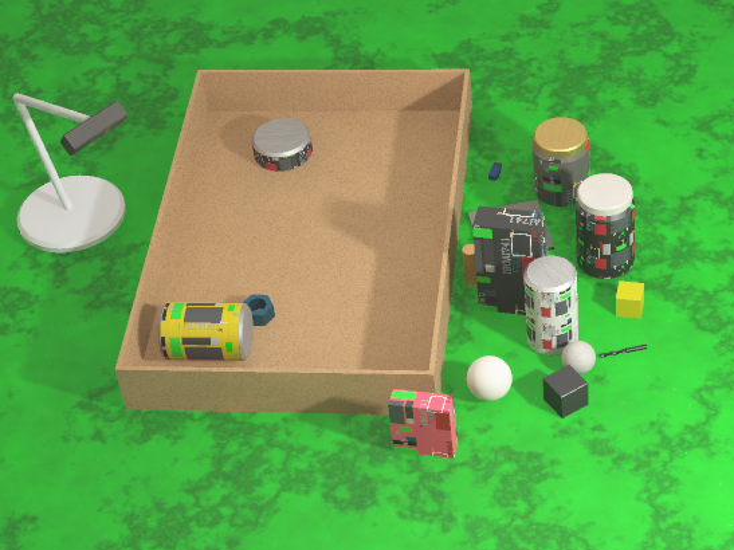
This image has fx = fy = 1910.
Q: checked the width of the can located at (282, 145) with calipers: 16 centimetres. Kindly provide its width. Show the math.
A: True span = 16.0 cm (from the question)
Answer: 16.0 cm
